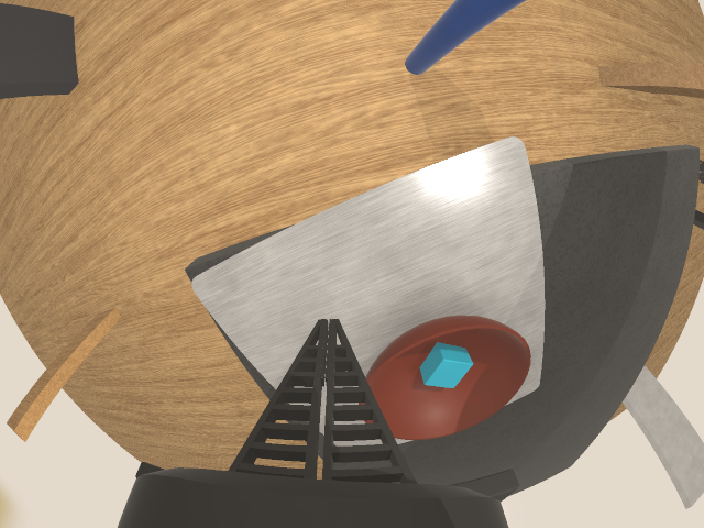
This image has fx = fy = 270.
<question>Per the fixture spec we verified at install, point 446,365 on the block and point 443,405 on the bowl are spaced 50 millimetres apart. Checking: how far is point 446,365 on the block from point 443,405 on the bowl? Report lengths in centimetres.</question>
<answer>5</answer>
